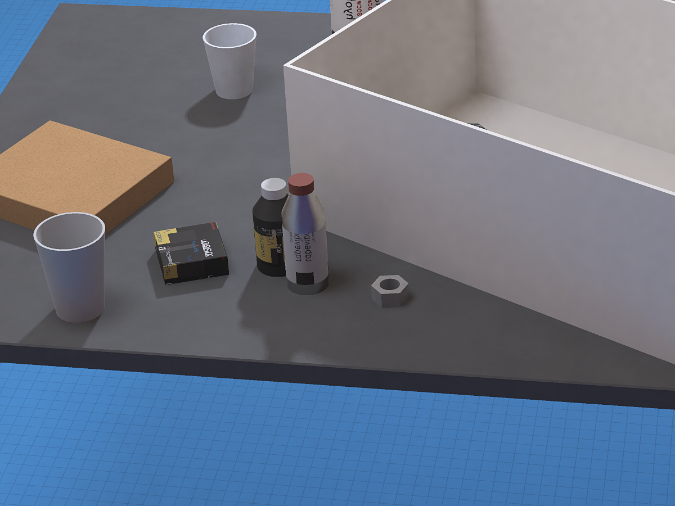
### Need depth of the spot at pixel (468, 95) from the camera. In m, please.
around 2.84 m

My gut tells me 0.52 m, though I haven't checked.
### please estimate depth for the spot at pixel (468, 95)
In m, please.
around 2.84 m

